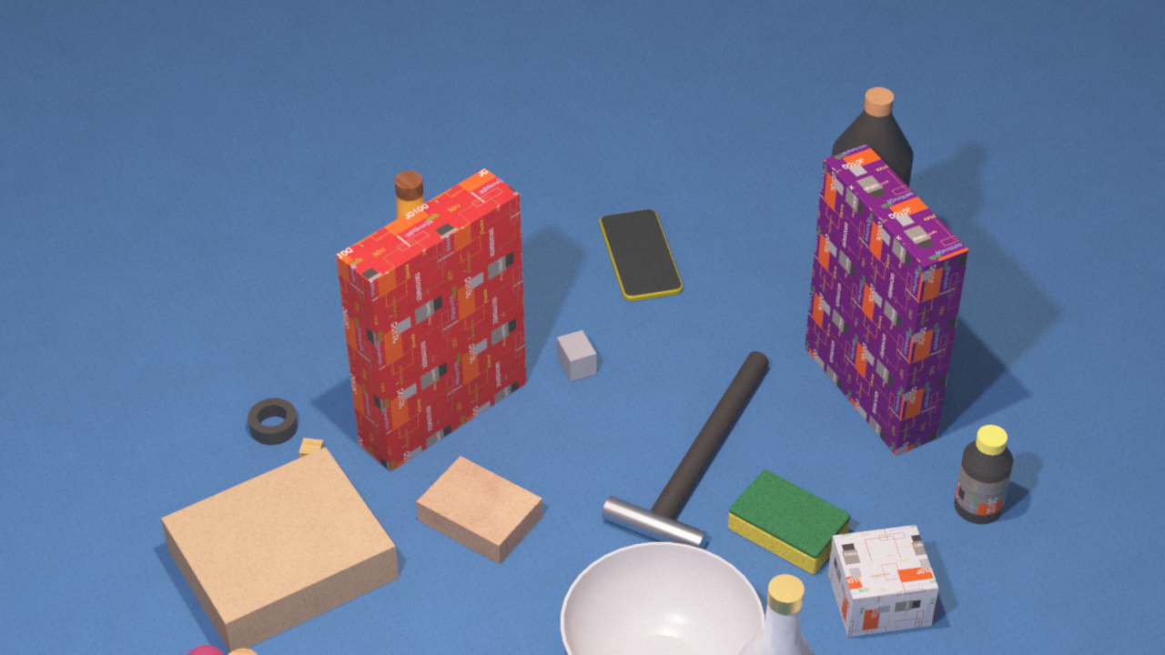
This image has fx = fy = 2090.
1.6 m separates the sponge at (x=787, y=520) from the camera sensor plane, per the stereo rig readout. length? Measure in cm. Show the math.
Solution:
Distance = 160.0 cm (given)
Opposite edges: (741, 495), (831, 544)
Size in the image = √((831 - 741)² + (544 - 495)²) = 102 px
Physical size = distance · size in the image / focal length = 160.0 · 102 / 2090 = 7.8 cm
